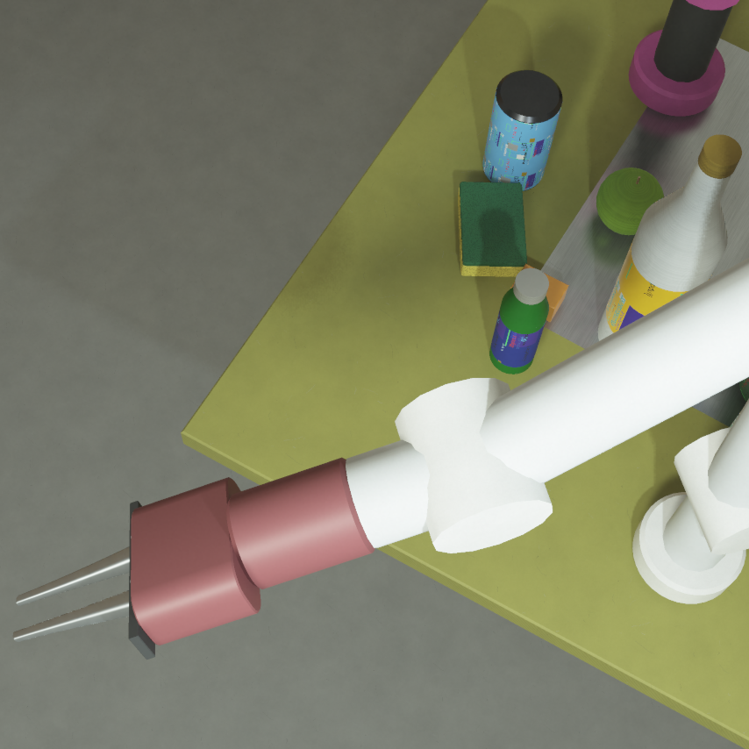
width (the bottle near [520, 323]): 4 cm
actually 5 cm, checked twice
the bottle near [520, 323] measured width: 5 cm
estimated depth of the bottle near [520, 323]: 129 cm
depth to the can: 139 cm
